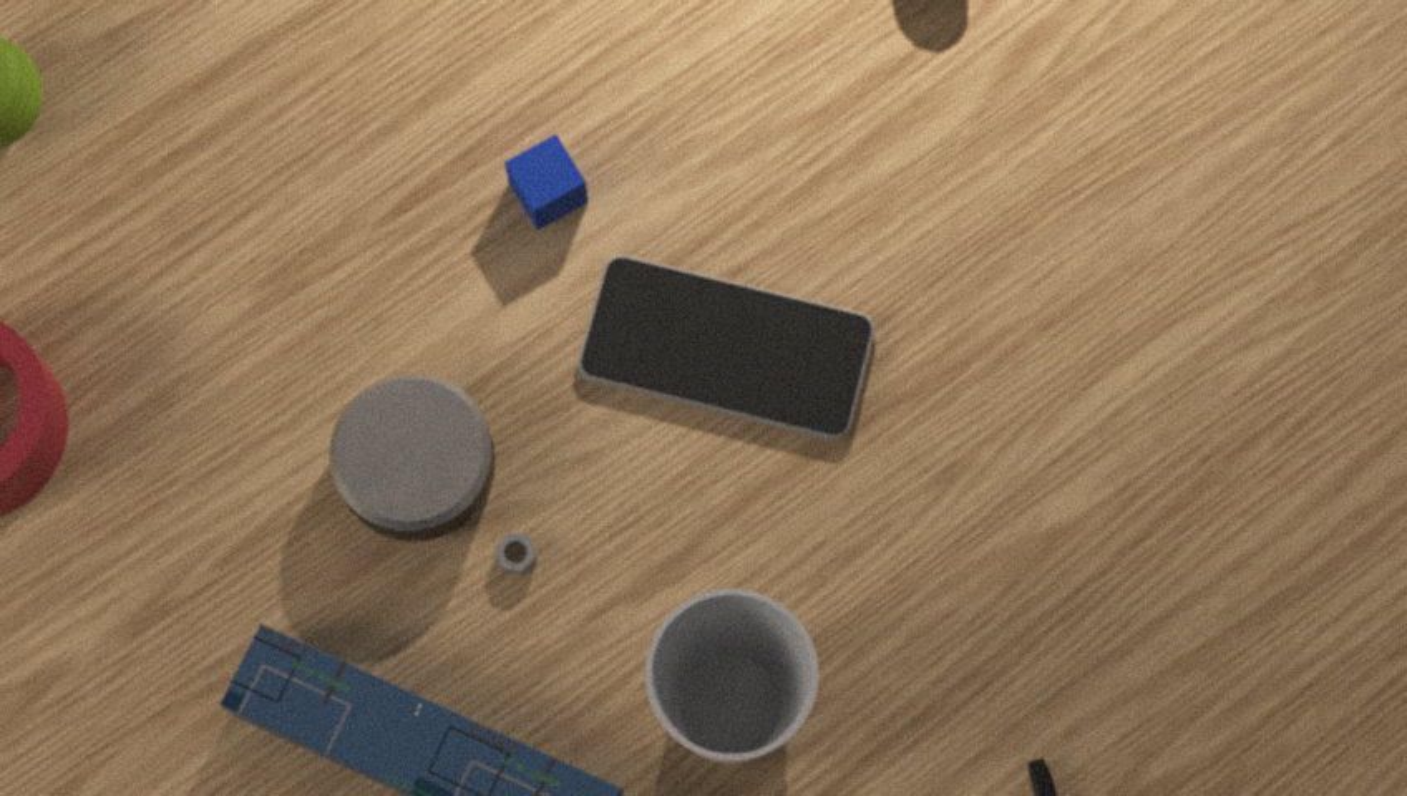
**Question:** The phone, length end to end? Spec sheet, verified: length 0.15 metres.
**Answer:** 0.15 metres.

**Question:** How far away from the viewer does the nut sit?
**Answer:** 1.37 metres.

